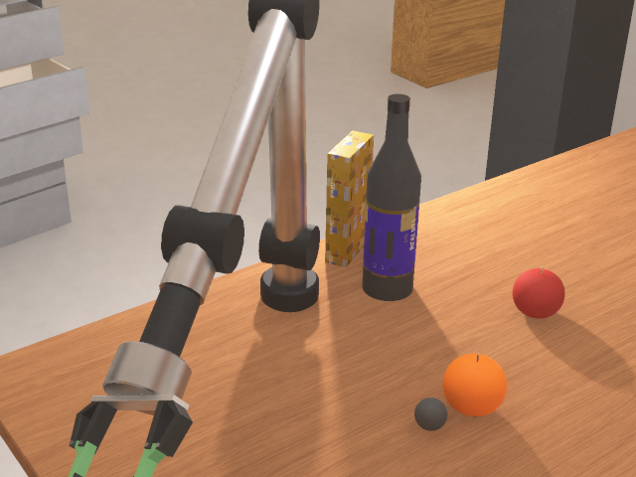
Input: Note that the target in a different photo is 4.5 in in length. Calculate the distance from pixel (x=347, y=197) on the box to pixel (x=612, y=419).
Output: Measured in 3D, the distance from pixel (x=347, y=197) on the box to pixel (x=612, y=419) is 19.3 in.
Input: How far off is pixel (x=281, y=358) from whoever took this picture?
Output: Pixel (x=281, y=358) is at a depth of 51.2 in.
